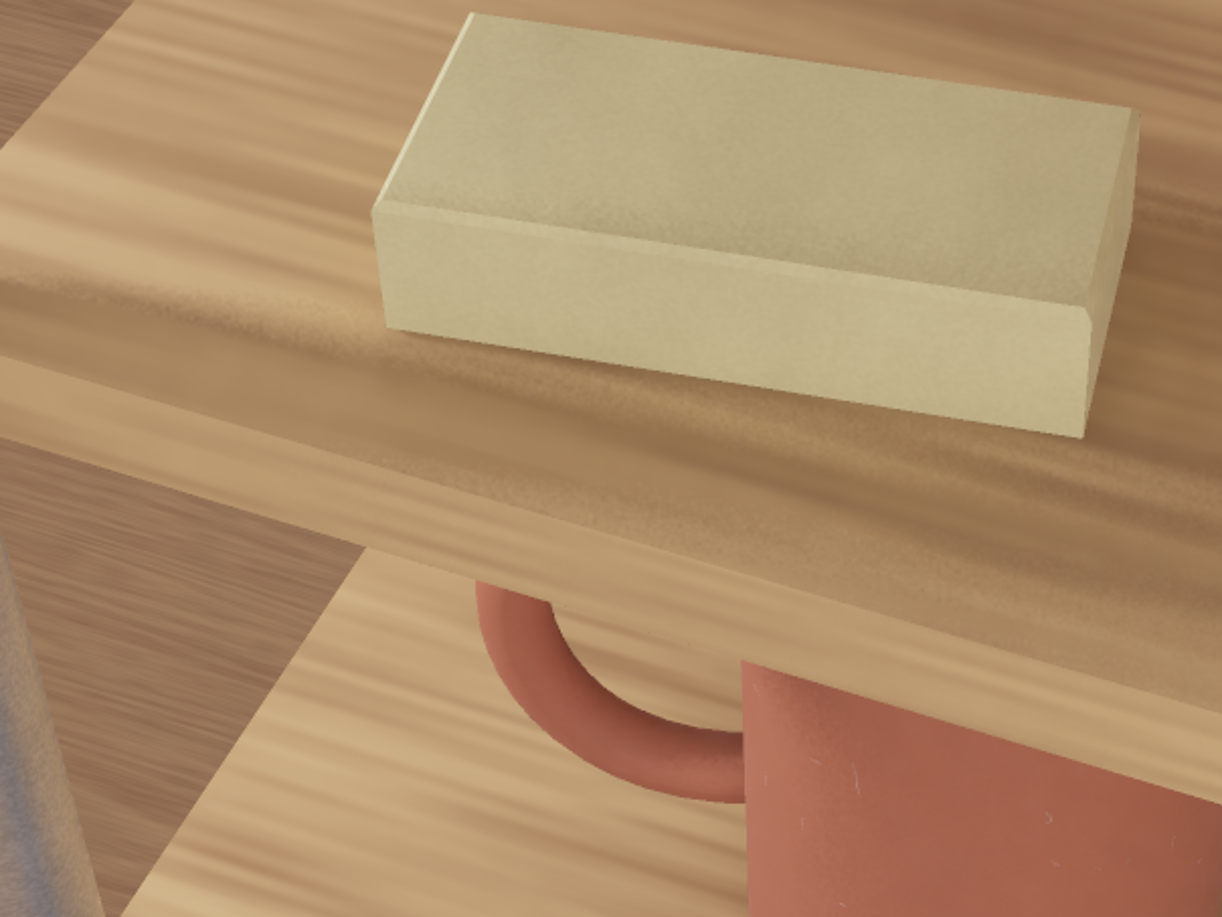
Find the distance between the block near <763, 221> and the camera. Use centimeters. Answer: 32
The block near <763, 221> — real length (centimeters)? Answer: 7.6
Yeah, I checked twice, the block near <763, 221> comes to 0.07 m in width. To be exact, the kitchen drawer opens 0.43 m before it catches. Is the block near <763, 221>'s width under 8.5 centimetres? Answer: Yes
